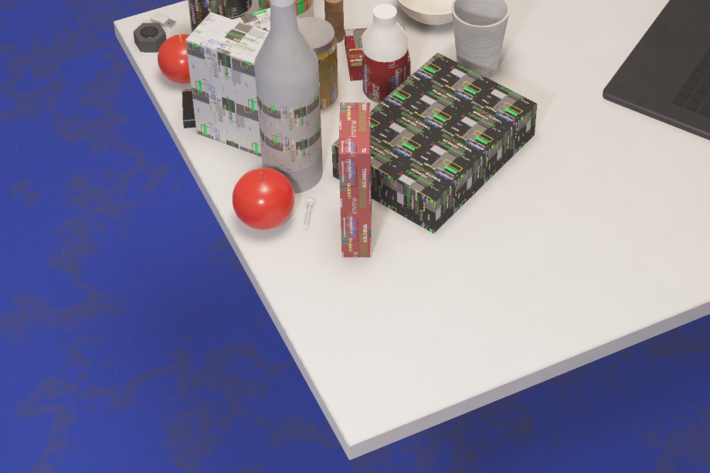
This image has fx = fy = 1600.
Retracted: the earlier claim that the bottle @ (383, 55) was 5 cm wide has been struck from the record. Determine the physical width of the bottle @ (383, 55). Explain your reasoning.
Distance from the camera: about 205.6 cm
Edge pixels: (362, 56), (407, 56)
Size in pixels = 407 - 362 = 45 px
Physical size = distance from the camera * size in pixels / focal length = 205.6 * 45 / 1600 = 5.8 cm
